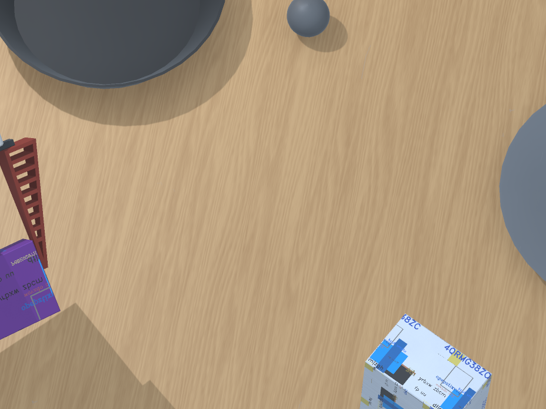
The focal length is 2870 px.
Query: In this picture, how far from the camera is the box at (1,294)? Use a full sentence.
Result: The box at (1,294) has a depth from the camera of 8.3 ft.
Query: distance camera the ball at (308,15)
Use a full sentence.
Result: Along the camera's viewing axis, the ball at (308,15) is 9.3 ft out.
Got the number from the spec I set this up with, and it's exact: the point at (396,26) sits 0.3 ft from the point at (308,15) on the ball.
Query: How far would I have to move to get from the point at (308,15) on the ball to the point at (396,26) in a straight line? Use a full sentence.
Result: In the real scene, the point at (308,15) on the ball and the point at (396,26) are separated by 0.3 ft, point to point.
